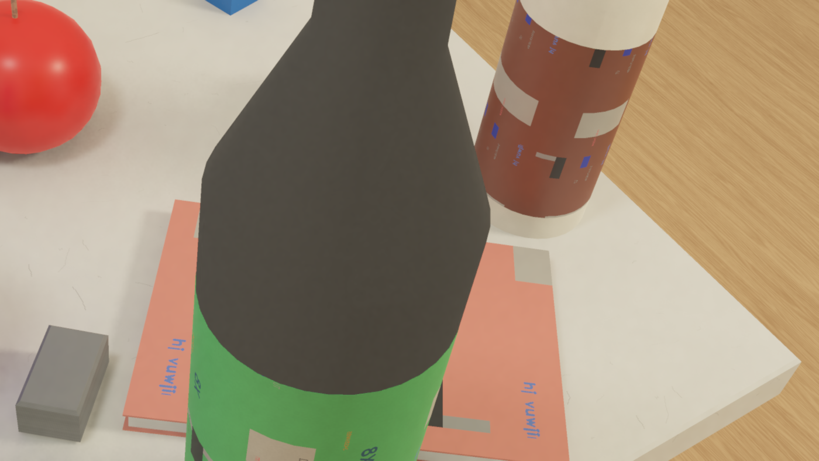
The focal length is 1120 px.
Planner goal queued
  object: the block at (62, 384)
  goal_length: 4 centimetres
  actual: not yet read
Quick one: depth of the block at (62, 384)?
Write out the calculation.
True size ~ 4.3 cm
Edges: (43, 435), (81, 330)
Size in the image = sqrt((81 - 43)**2 + (435 - 330)**2) = 112 px
Distance = focal length * true size / size in the image = 1120 * 4.3 / 112 = 43.0 cm
